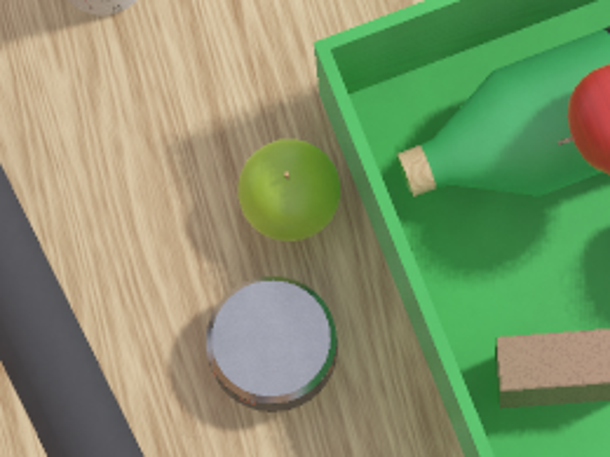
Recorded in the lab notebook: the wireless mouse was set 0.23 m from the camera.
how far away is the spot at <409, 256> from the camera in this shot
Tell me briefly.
It's 2.7 m away.
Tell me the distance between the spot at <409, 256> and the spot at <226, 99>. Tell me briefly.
0.22 m or so.
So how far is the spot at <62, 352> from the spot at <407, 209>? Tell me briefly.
Roughly 0.31 m in a straight line.
